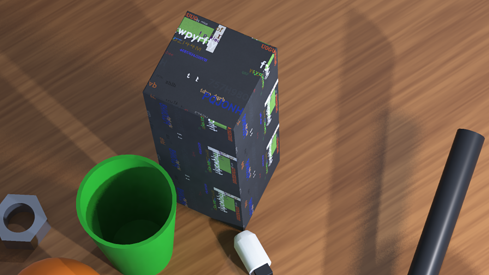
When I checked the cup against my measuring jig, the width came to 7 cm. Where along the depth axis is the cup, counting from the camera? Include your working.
True size = 7.0 cm, as given
Edge pixels: (96, 243), (172, 182)
Size in the image = √((172 - 96)² + (243 - 182)²) = 97 px
Focal length ≈ 1430 px
Distance from the camera = focal length × true size / size in the image = 1430 × 7.0 / 97 = 103.2 cm
